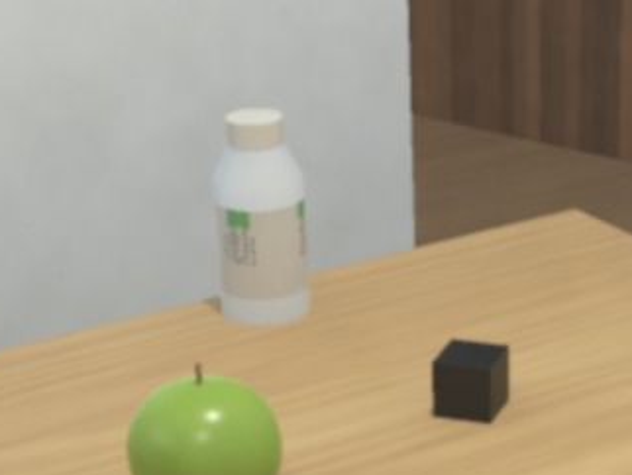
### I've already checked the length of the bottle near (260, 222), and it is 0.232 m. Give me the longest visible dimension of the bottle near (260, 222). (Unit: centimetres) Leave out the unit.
23.2

